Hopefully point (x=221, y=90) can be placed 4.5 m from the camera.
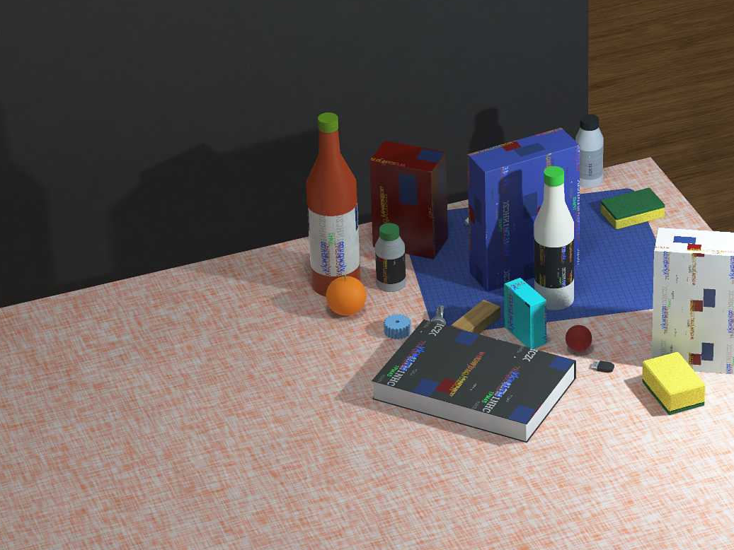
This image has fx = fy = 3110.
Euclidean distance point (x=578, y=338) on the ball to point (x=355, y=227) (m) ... 0.4
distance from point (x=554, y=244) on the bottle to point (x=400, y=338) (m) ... 0.3
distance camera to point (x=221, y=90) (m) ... 5.1
